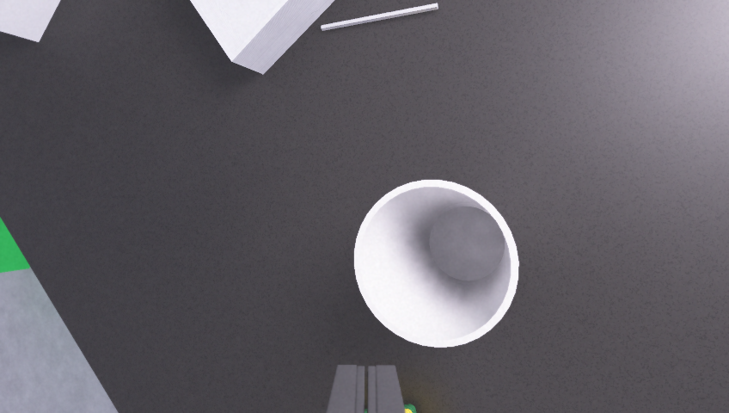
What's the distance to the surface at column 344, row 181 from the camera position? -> The camera is 319 mm from the surface at column 344, row 181.
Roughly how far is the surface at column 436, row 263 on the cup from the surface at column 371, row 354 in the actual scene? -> Just about 80 mm.
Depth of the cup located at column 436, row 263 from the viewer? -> The camera is 292 mm from the cup located at column 436, row 263.
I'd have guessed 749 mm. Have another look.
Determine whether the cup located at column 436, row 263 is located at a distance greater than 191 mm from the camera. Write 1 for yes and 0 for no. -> 1
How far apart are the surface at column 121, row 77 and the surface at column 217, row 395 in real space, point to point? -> Somewhere around 280 mm.
